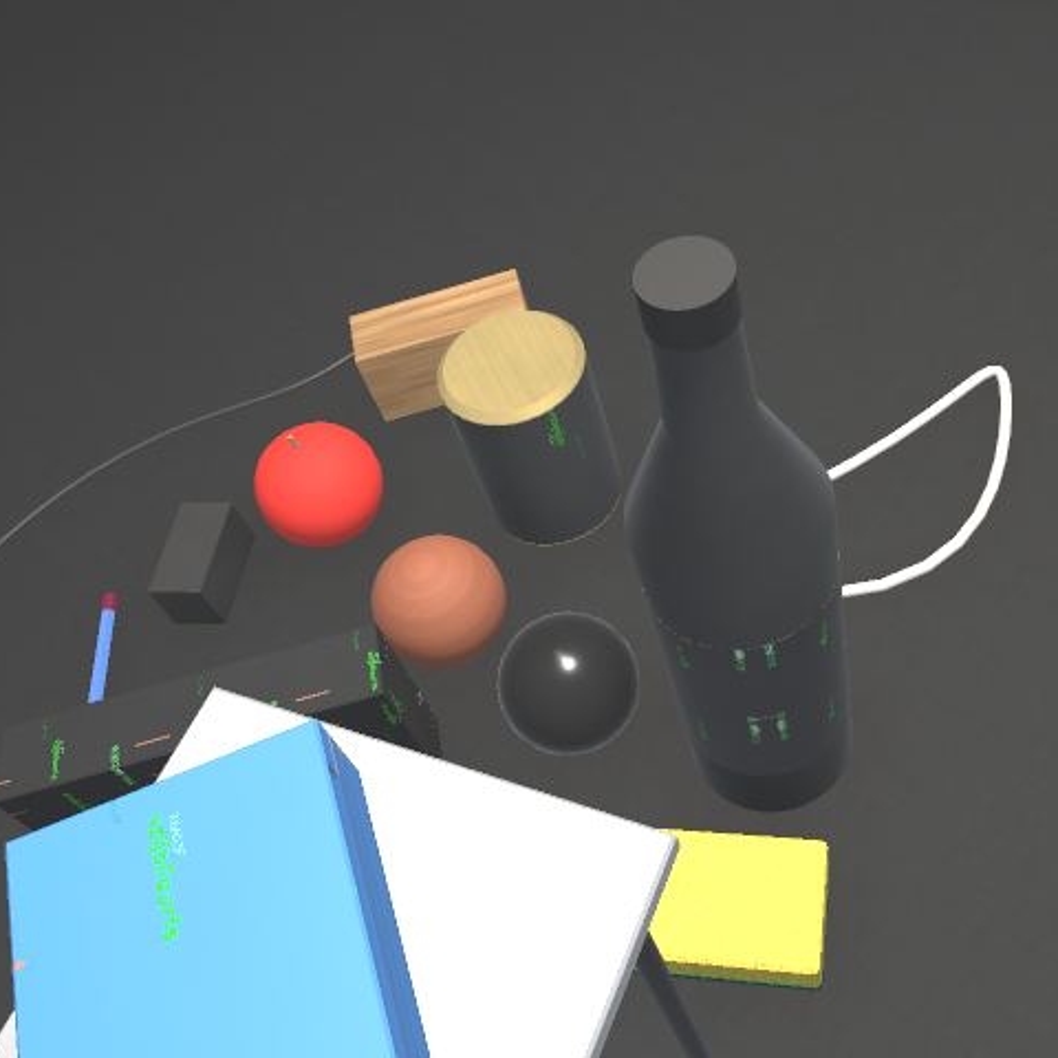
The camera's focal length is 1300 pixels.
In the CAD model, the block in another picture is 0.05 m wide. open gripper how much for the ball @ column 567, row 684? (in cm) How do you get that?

Depth ~ 59.2 cm
Endpoints: (499, 684), (638, 684)
Size in the image = 638 - 499 = 139 px
Real size = depth * size in the image / focal length = 59.2 * 139 / 1300 = 6.3 cm
